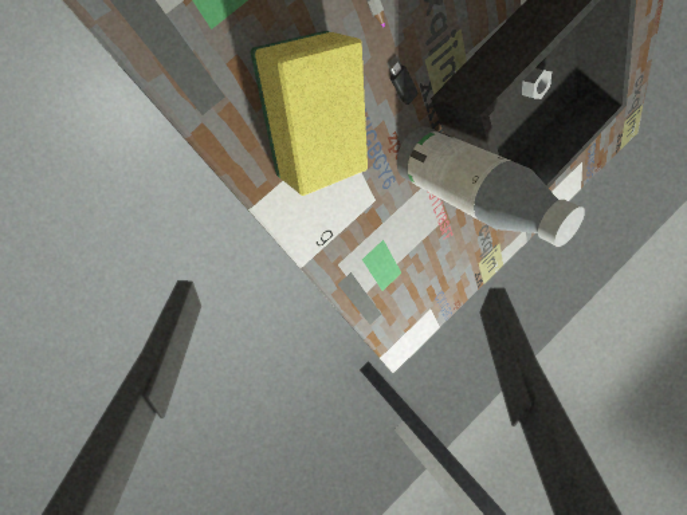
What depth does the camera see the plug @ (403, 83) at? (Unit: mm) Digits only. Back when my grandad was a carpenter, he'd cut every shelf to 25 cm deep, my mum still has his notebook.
315

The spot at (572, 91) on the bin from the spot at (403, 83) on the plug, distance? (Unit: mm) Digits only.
265

